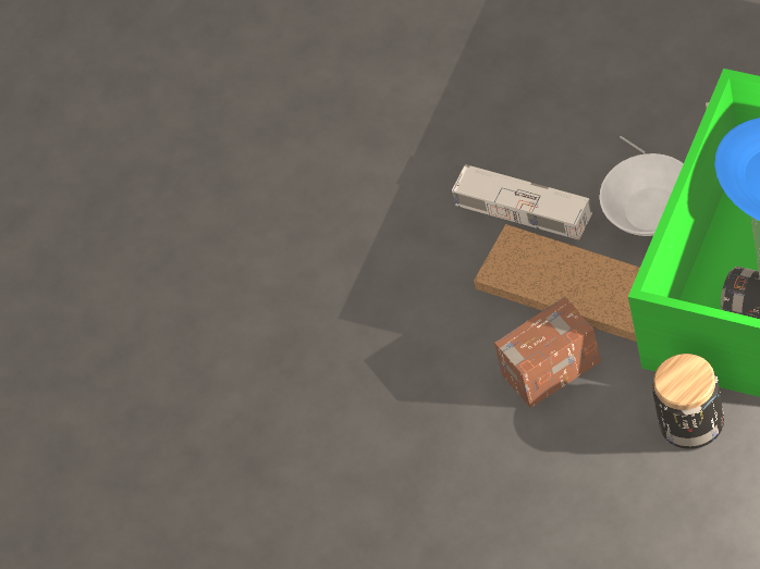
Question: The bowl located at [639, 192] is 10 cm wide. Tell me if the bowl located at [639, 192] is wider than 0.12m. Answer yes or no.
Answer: No.

